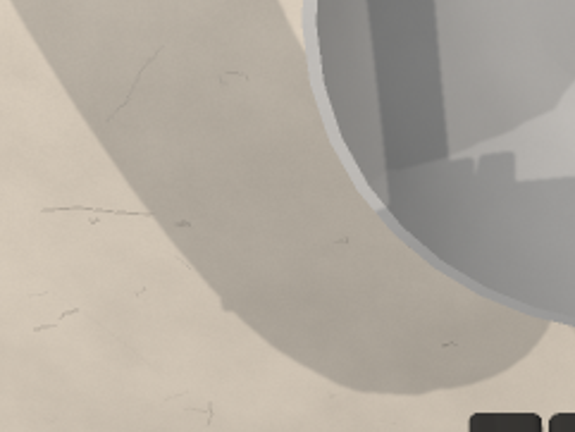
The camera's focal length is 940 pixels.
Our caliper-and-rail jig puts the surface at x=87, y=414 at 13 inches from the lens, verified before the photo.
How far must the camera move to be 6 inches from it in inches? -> 7 inches
